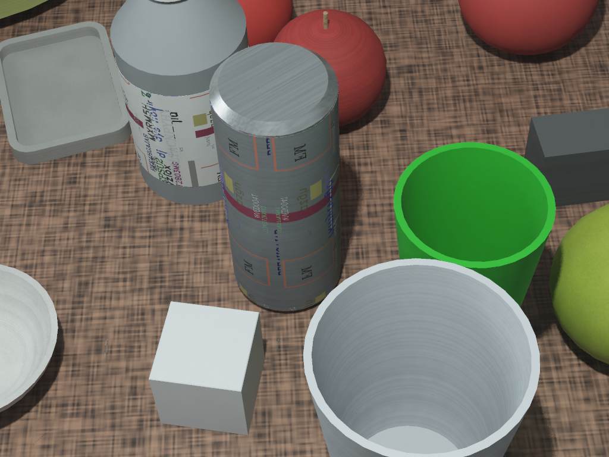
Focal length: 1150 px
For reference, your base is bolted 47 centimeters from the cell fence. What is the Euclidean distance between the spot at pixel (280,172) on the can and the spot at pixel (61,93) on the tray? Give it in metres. 0.225
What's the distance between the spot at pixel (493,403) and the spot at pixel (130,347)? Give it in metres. 0.183
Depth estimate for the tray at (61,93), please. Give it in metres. 0.651
